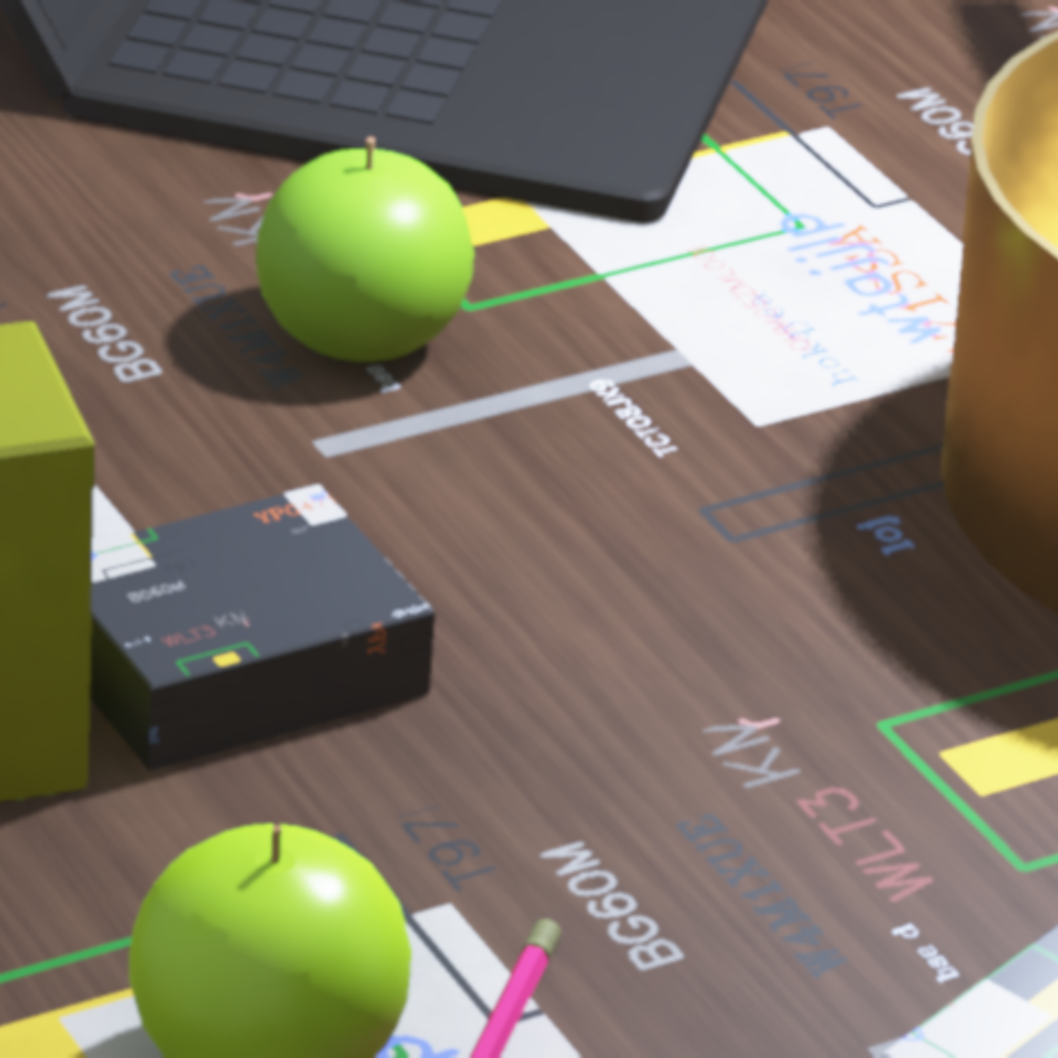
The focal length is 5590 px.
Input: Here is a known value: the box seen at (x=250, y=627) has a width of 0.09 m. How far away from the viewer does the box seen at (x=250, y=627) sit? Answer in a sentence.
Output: The camera is 1.52 m from the box seen at (x=250, y=627).
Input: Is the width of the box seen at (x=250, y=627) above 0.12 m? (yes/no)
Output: no
